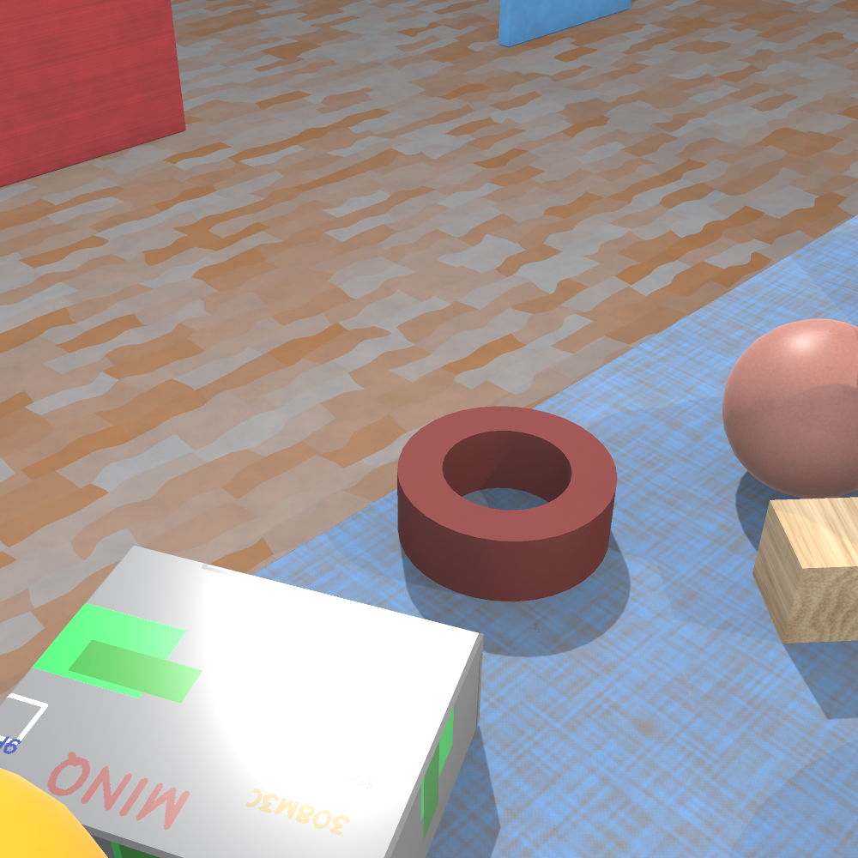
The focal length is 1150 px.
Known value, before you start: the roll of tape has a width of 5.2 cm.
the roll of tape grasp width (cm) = 5.2
